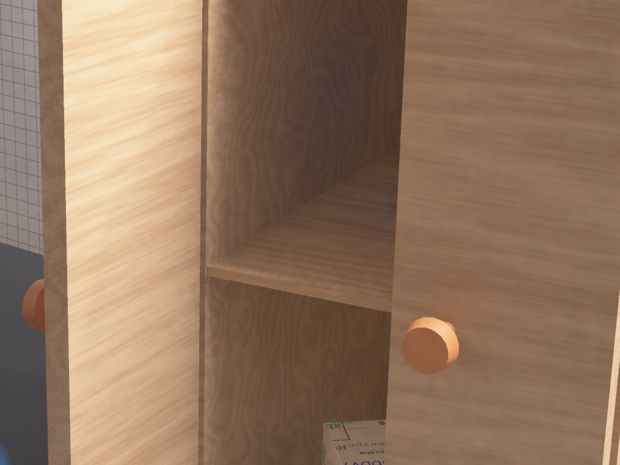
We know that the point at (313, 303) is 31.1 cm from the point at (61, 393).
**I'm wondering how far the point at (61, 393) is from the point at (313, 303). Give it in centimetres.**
Based on your figure, 31.1 cm.

